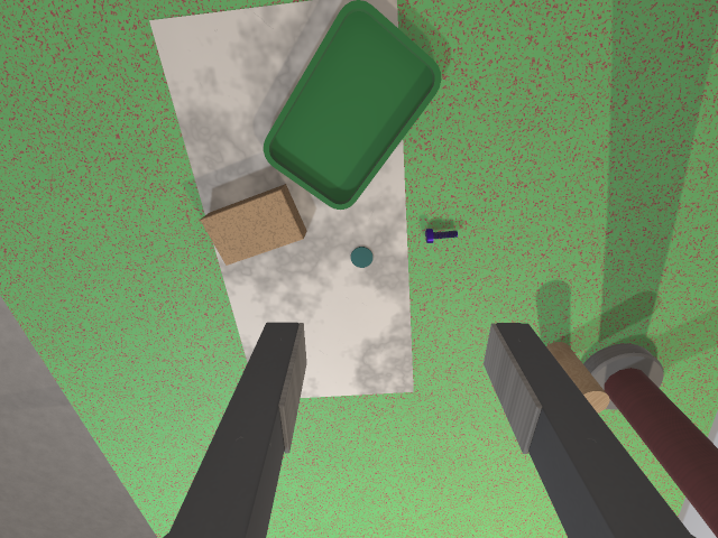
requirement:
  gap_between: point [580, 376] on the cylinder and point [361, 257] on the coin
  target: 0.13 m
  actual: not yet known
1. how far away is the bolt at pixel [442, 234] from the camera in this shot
about 0.378 m
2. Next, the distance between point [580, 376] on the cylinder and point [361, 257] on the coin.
about 0.265 m
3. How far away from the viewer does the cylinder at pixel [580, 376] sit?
about 0.391 m
